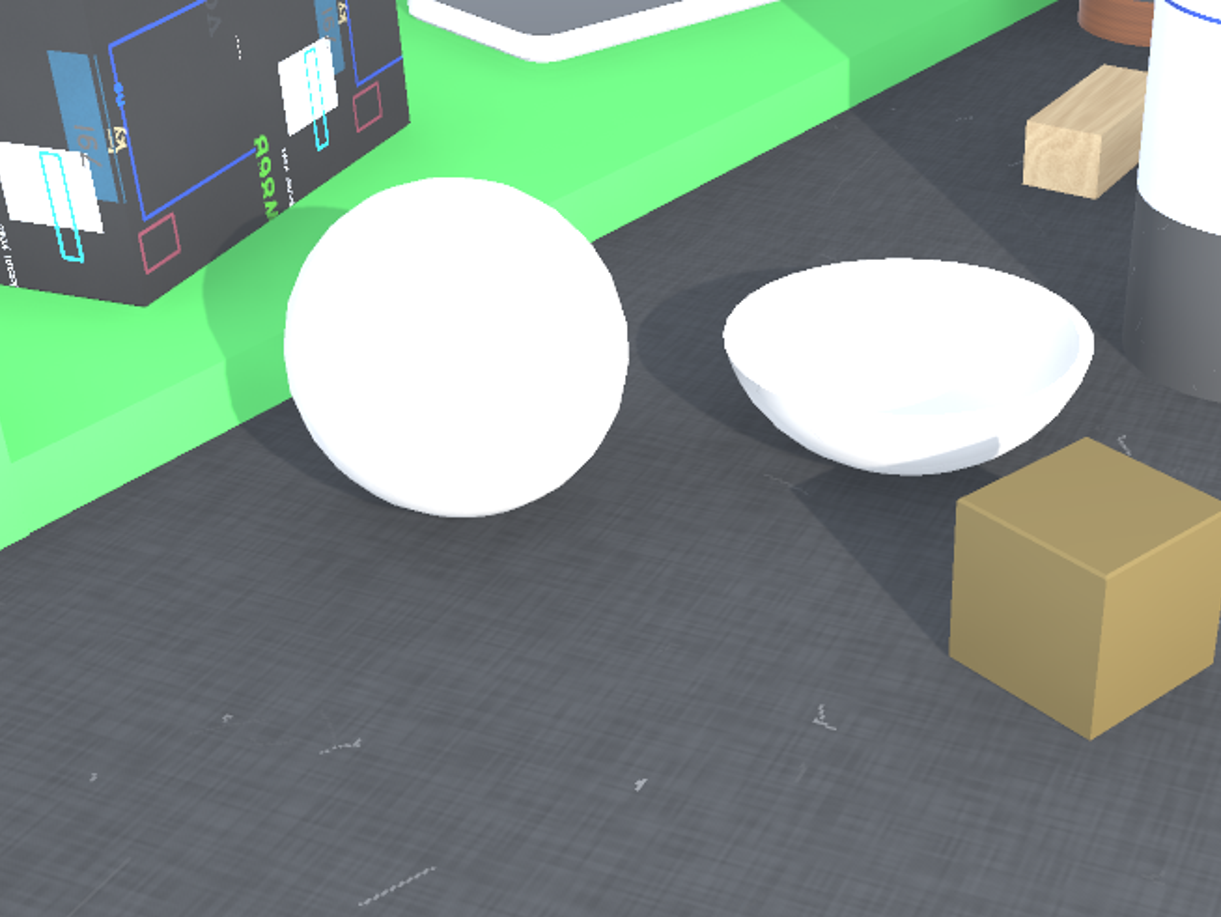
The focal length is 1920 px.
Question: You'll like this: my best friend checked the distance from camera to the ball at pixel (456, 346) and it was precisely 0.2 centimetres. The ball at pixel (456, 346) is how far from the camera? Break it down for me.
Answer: 0.2 centimetres can't be right, so I'll go by the picture.
Physical span ≈ 6.4 cm
Endpoints: (284, 347), (626, 347)
Apparent span = 626 - 284 = 342 px
Depth = focal length * physical span / apparent span = 1920 * 6.4 / 342 = 35.9 cm
